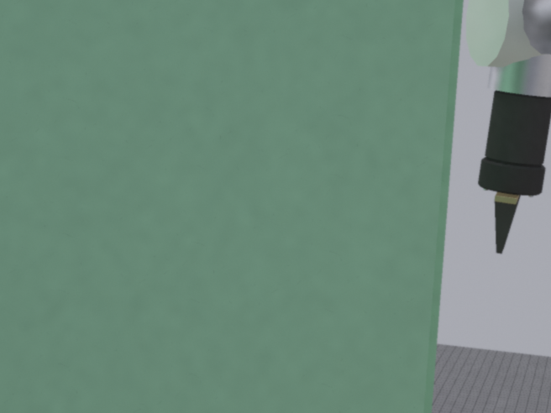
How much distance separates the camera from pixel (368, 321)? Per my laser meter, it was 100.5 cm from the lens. 100.5 cm
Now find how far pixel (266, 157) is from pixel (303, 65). around 8.1 cm
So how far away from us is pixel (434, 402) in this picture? around 602.7 cm
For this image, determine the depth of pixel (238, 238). around 100.6 cm
